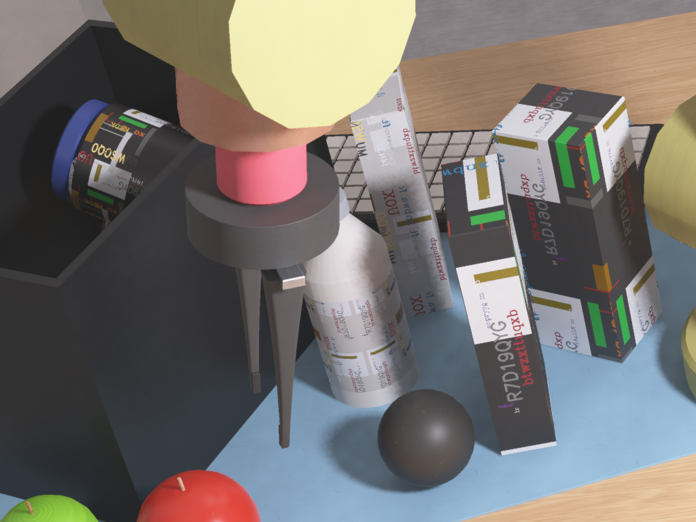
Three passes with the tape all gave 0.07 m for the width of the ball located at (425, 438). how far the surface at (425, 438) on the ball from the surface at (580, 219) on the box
0.2 m
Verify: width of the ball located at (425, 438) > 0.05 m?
yep
